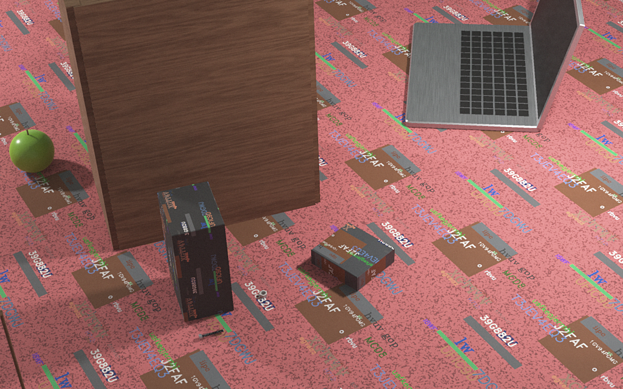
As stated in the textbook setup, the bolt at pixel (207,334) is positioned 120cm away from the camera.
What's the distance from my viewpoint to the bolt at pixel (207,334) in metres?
1.2m
